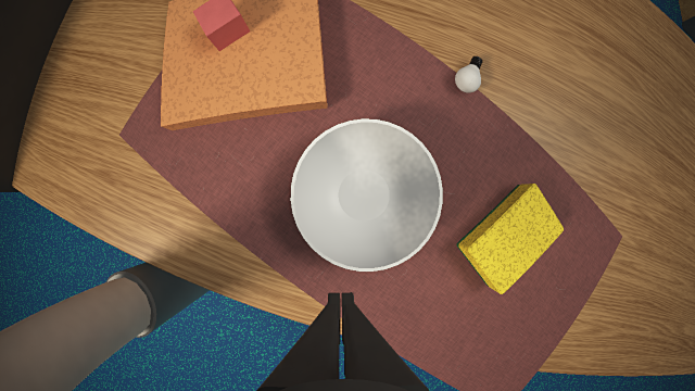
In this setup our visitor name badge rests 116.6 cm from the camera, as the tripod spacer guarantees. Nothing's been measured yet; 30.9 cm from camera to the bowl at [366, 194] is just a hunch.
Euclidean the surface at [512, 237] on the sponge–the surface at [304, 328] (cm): 94
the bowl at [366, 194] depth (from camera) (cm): 35.4
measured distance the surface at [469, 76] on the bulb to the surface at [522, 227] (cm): 17.5
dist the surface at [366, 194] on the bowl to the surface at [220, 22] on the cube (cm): 24.1
